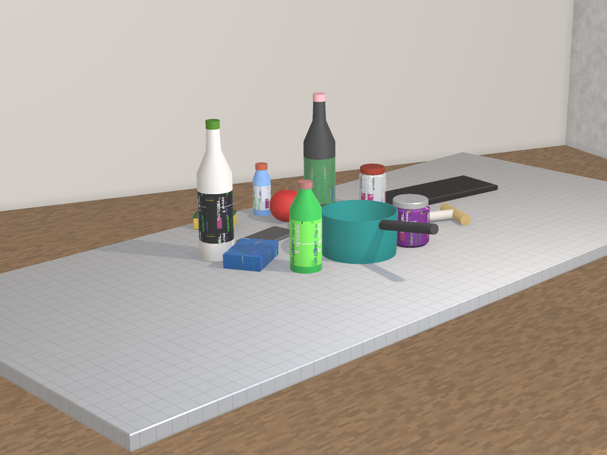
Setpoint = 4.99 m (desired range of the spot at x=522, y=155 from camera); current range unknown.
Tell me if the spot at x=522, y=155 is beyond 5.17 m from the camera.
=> yes
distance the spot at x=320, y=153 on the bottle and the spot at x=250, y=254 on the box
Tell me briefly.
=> Around 0.4 m, point to point.
